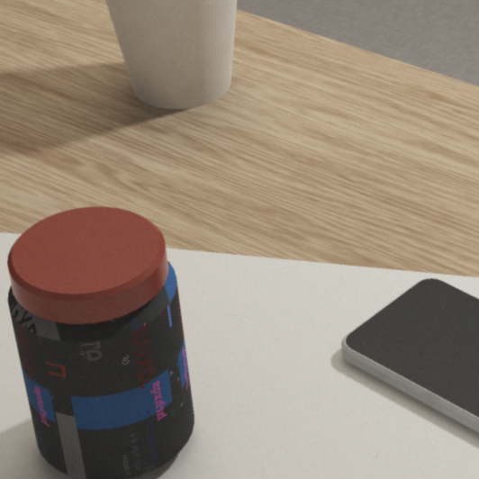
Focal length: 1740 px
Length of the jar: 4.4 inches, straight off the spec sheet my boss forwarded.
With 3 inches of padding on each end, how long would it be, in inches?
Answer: It works out to 10.4 inches.
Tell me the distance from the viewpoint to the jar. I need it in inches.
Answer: 26.3 inches.
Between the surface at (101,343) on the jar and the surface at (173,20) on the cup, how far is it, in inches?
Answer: I get 11.3 inches.
